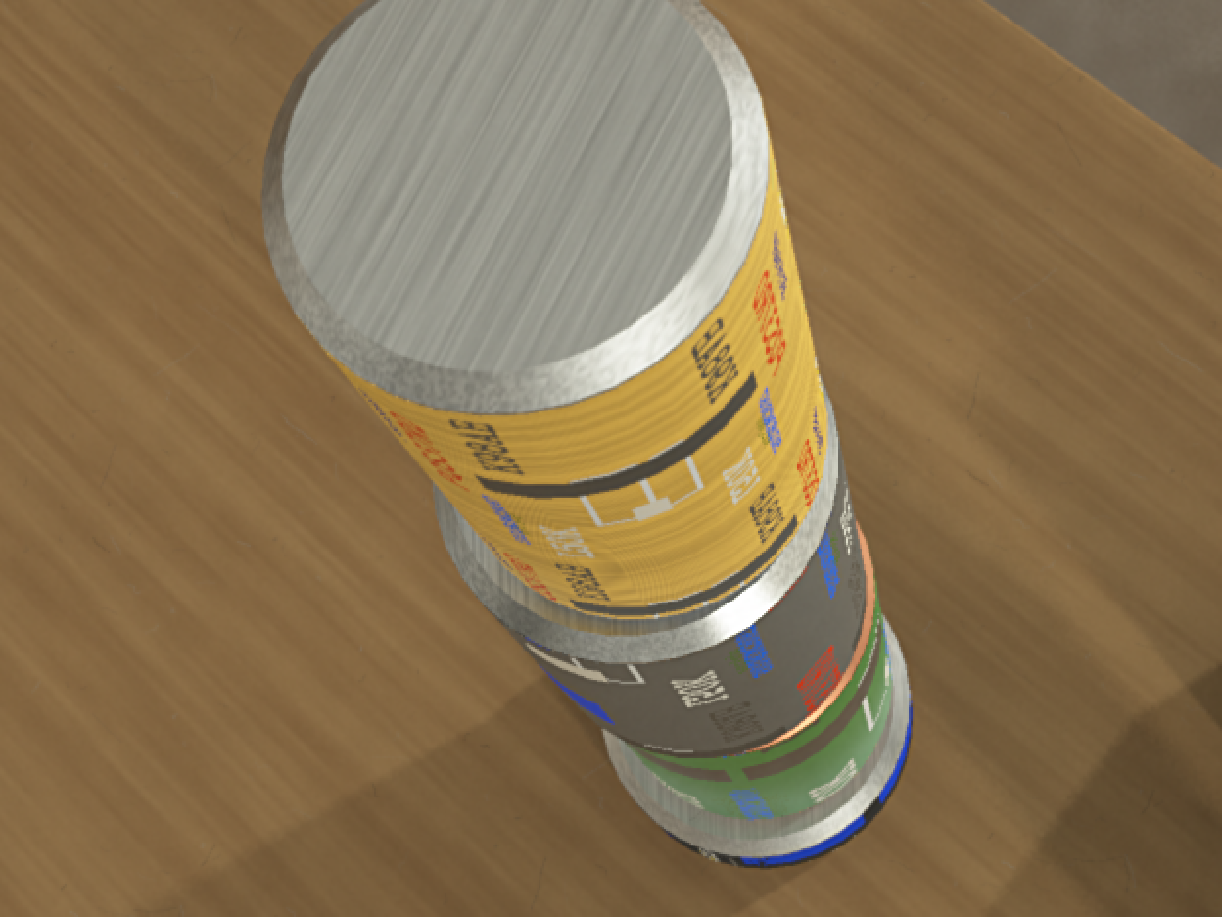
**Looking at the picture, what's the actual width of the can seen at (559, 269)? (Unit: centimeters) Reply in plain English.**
The width of the can seen at (559, 269) is 6.5 centimeters.

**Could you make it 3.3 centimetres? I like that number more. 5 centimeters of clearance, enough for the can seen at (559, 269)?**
Nope

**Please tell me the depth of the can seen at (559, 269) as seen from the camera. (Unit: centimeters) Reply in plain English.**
The depth of the can seen at (559, 269) is 26.6 centimeters.

